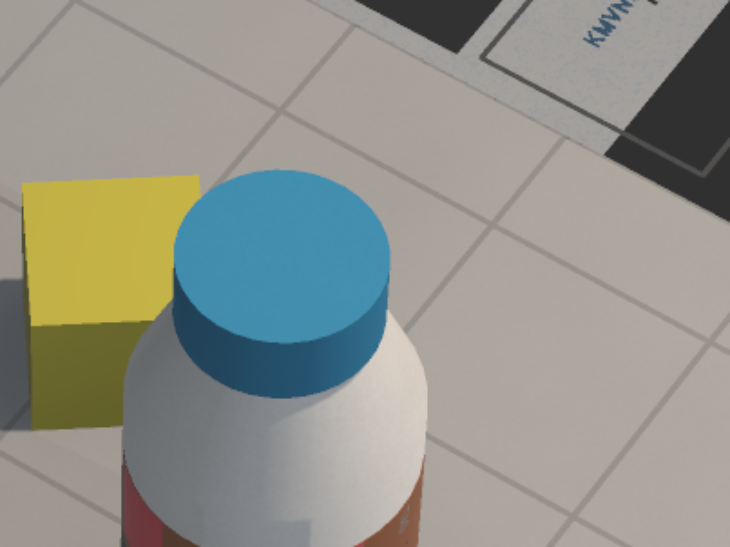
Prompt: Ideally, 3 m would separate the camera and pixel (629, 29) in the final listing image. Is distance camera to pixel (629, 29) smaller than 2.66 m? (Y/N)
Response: Y

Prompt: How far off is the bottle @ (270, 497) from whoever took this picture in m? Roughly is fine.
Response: 0.88

